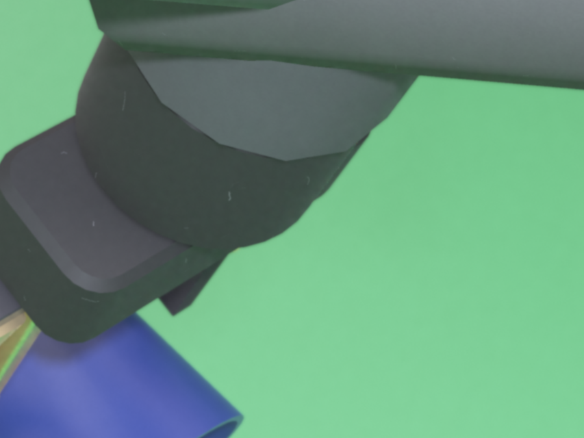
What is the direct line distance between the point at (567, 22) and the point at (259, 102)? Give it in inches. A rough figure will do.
About 3 in
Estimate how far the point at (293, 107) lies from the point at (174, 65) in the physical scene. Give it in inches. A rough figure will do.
About 1 in
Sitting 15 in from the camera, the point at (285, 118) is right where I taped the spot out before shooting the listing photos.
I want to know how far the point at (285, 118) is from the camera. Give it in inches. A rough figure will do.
15 in
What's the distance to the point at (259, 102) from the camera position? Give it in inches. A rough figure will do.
About 15 in
